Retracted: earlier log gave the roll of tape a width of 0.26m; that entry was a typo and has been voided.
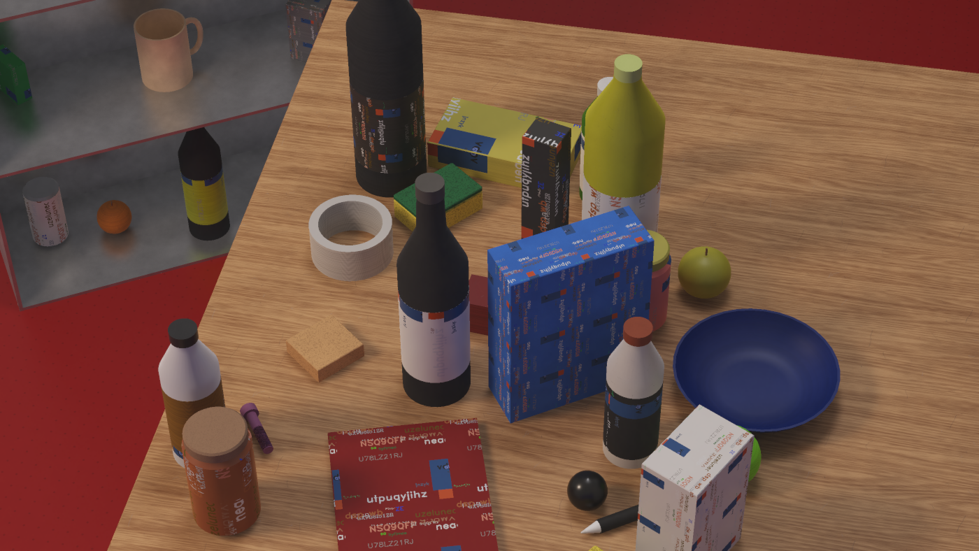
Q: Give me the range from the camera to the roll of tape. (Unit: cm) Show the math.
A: Physical span ≈ 9.6 cm
Endpoints: (310, 240), (392, 235)
Apparent span = √((392 − 310)² + (240 − 235)²) = 82 px
Focal length ≈ 2040 px
Distance from the camera = focal length × physical span ÷ apparent span = 2040 × 9.6 ÷ 82 = 238.8 cm
